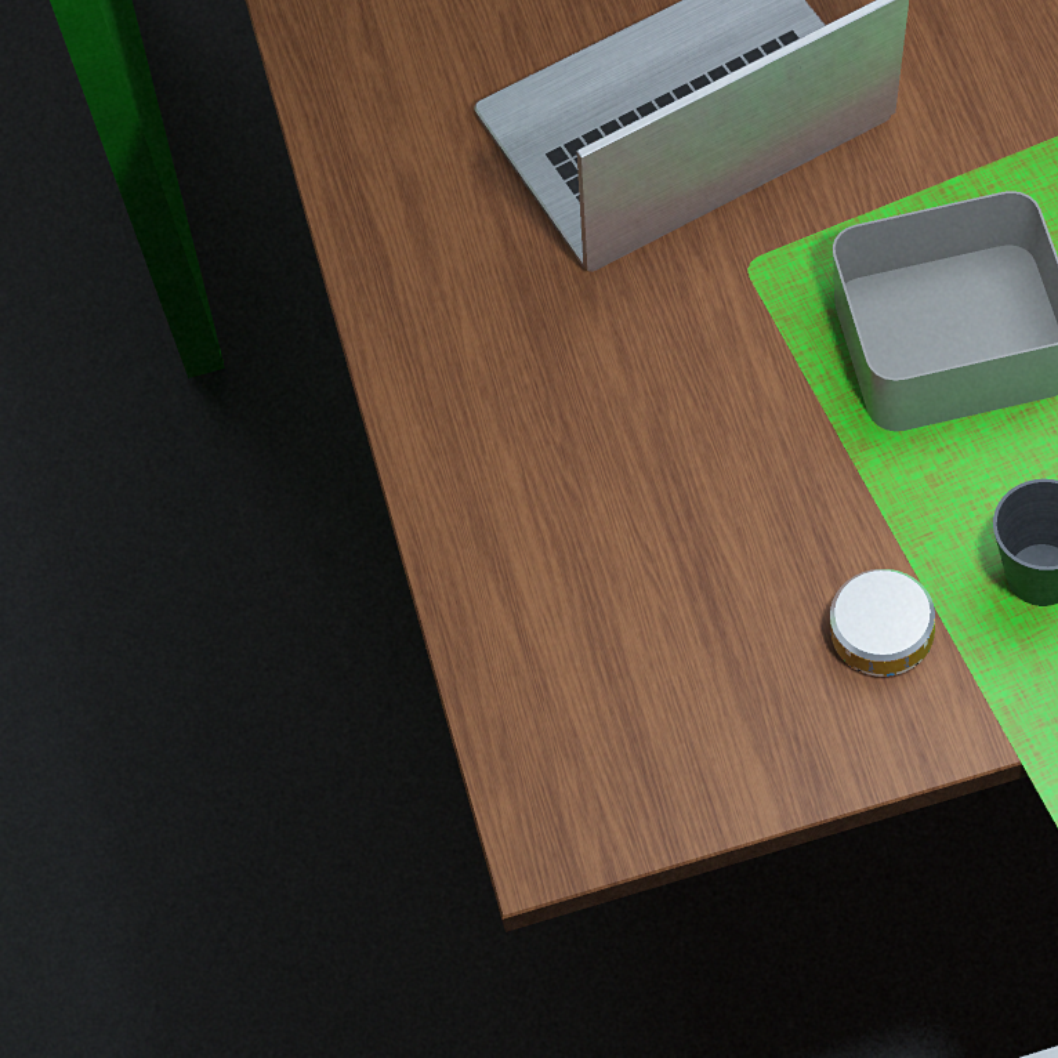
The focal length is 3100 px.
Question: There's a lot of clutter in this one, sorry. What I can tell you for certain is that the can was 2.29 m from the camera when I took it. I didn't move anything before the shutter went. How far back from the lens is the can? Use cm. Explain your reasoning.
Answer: Depth = 229.0 cm (your figure)
No estimate is needed, so the answer is 229.0 cm.
